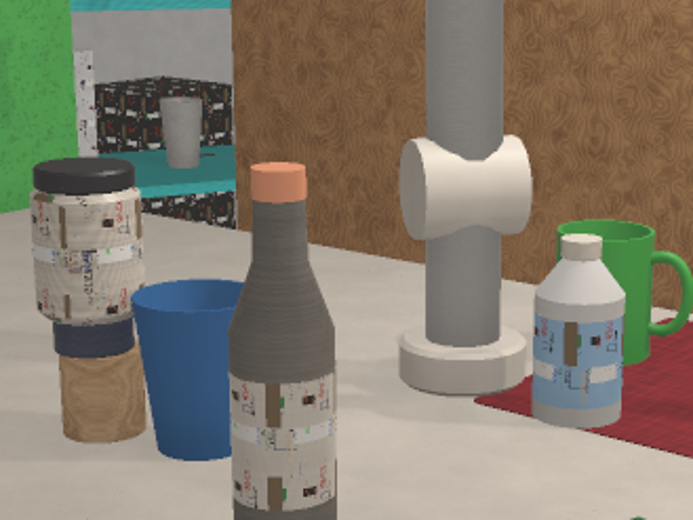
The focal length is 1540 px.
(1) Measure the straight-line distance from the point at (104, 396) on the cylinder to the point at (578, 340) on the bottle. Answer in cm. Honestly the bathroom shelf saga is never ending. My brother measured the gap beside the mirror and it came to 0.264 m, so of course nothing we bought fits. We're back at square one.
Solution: 33.5
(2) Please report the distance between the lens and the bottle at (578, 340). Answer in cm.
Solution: 109.5
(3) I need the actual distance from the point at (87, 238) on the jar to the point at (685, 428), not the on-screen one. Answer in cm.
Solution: 44.4
